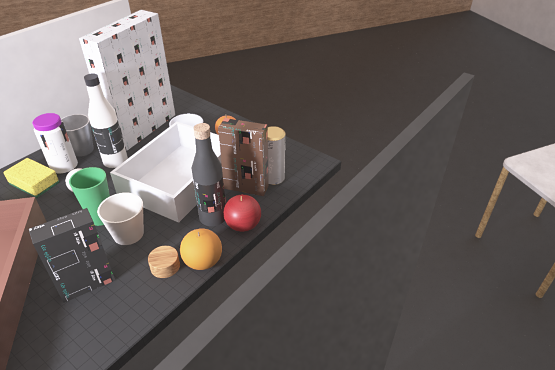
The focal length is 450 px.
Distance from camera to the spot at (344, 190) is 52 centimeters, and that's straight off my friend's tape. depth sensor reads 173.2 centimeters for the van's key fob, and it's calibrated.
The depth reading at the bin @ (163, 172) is 97.4 centimeters.
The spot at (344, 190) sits 52 centimeters from the camera.
